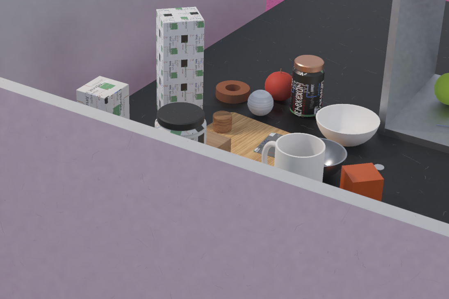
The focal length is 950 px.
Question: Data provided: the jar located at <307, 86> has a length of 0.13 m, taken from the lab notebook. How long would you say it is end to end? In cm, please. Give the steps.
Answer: Real size: about 13.0 cm (from the question)
Answer: 13.0 cm
